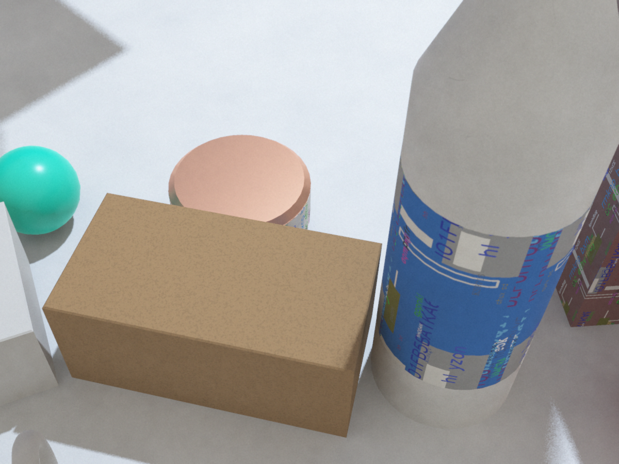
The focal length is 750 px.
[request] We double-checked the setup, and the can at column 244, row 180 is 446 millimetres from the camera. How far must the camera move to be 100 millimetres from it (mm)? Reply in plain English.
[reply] That would be 346 millimetres.
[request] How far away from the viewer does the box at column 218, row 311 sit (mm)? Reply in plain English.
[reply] The depth is 349 millimetres.
